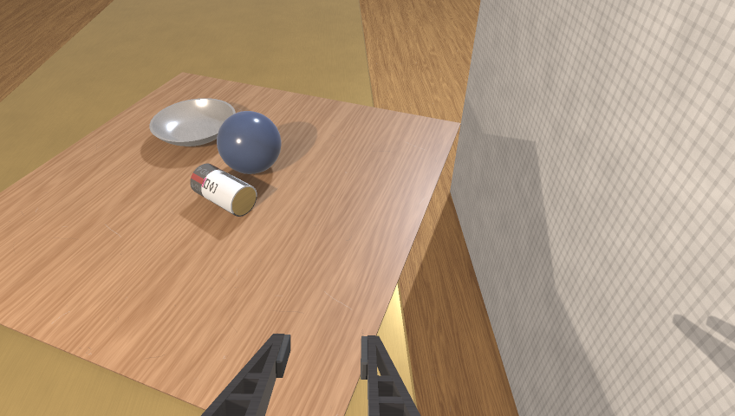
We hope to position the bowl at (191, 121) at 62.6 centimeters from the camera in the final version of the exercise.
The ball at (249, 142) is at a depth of 43.6 centimeters.
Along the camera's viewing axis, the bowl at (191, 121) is 55.5 centimeters out.
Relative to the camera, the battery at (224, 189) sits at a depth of 41.6 centimeters.
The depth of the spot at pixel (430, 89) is 225.5 centimeters.
